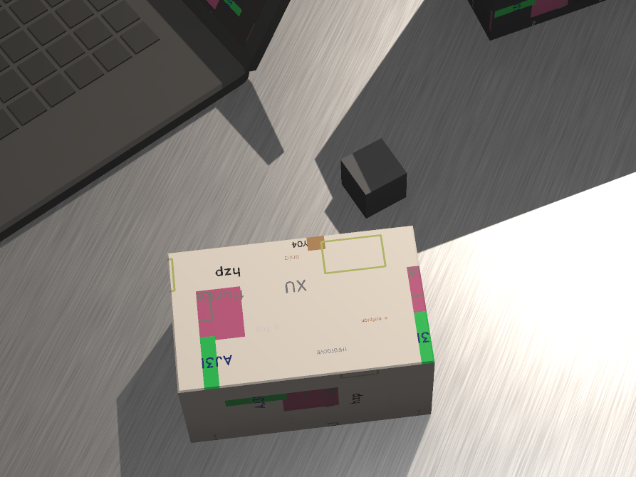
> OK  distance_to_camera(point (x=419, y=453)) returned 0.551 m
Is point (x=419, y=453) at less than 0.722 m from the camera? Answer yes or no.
yes
